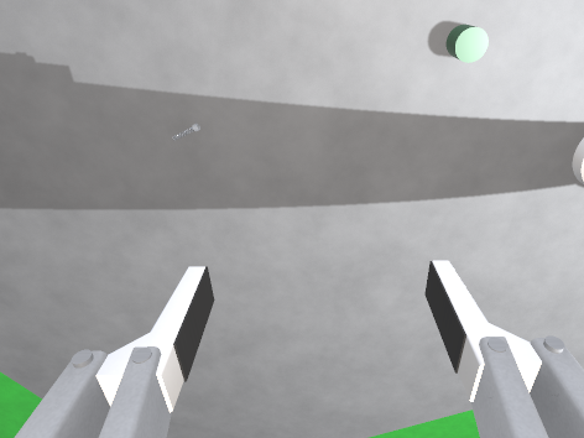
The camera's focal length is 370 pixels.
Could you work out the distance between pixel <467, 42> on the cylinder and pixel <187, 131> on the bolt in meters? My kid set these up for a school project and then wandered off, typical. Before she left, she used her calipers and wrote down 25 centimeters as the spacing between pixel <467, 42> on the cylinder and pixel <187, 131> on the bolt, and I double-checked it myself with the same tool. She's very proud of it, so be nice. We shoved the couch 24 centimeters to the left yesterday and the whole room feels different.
0.25m
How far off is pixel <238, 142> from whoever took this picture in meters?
0.357m
